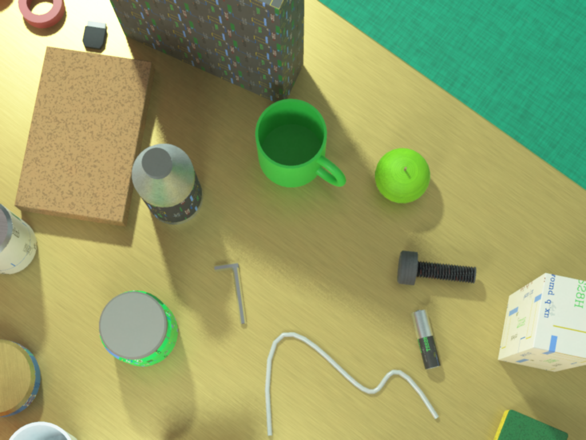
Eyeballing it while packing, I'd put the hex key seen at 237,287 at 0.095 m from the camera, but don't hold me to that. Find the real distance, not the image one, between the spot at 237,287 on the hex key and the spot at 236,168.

Around 0.141 m, point to point.

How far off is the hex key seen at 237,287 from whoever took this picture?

Roughly 1.306 m from the viewpoint.

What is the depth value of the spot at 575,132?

I'd estimate 1.967 m.

